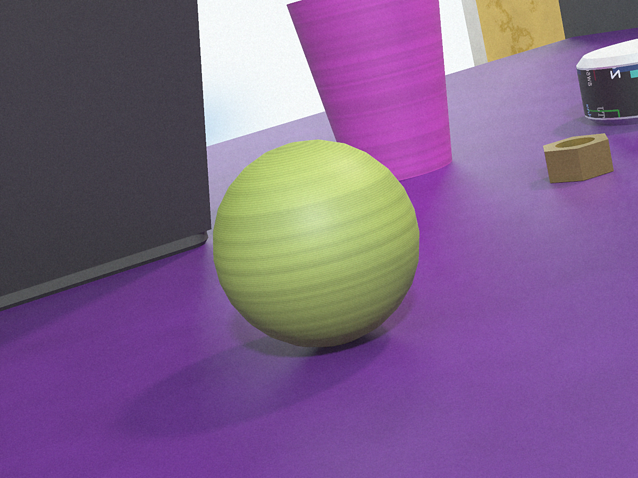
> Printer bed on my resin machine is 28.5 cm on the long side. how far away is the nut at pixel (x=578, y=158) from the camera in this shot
I'd estimate 39 cm.
